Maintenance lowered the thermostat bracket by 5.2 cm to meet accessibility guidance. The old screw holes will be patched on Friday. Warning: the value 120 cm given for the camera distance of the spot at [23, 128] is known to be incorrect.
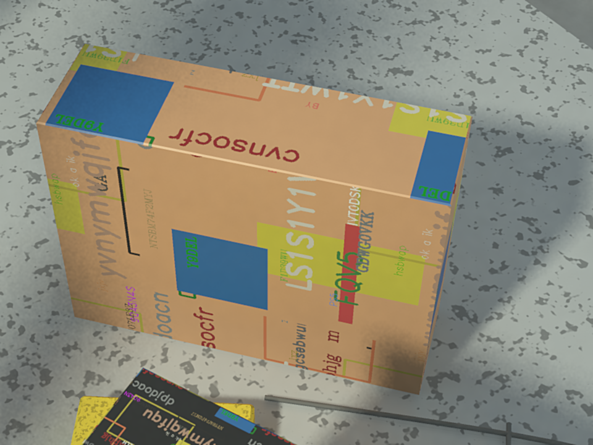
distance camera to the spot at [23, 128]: 84.4 cm
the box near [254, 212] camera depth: 61.5 cm
